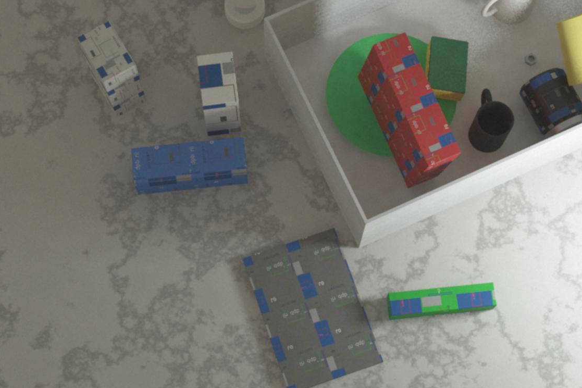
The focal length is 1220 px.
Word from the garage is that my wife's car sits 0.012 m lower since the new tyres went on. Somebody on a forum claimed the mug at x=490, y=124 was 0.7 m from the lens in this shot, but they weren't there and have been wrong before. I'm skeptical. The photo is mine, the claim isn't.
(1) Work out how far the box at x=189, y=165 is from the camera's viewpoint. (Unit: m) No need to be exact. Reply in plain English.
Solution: Seen from the camera, the box at x=189, y=165 lies at a depth of 2.1 m.
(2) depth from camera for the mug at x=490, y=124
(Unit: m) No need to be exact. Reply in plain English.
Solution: The mug at x=490, y=124 has a depth from the camera of 2.2 m.
